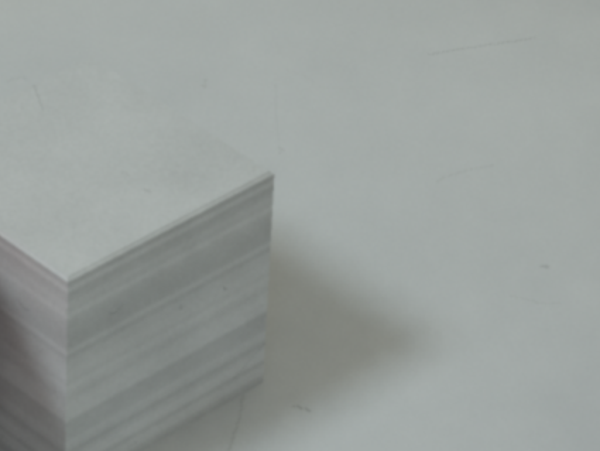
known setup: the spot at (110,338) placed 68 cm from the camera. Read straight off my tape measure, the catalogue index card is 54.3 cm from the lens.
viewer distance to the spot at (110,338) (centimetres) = 68
